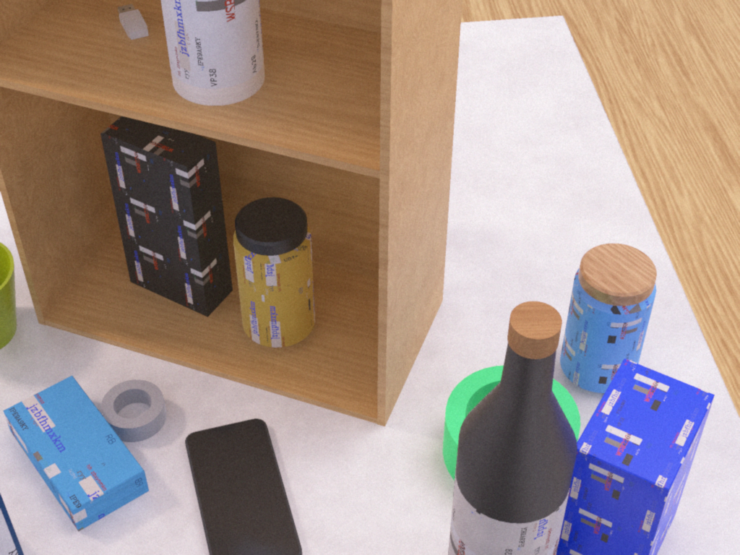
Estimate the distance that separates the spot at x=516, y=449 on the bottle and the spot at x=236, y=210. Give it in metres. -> 0.485
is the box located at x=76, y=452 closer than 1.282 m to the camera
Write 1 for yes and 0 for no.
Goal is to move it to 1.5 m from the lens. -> 1
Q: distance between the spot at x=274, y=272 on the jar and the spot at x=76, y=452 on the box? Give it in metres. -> 0.216
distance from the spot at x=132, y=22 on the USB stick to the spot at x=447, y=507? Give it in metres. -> 0.456
